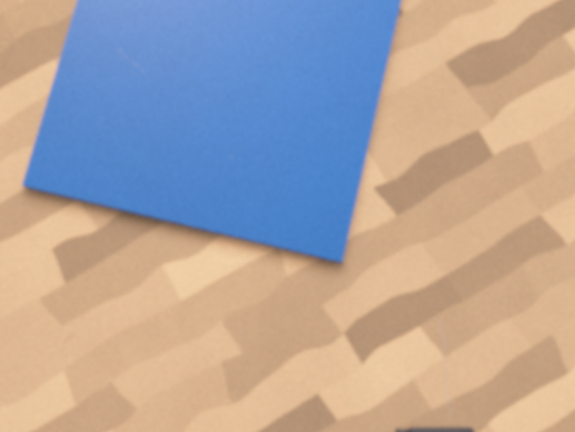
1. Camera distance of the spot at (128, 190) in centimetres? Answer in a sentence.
The camera is 23.2 centimetres from the spot at (128, 190).
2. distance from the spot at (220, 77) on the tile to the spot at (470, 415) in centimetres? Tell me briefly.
About 10.2 centimetres.
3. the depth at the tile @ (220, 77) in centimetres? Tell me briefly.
Looks like 23.8 centimetres.
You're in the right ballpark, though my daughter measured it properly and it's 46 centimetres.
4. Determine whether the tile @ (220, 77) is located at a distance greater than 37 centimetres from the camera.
yes
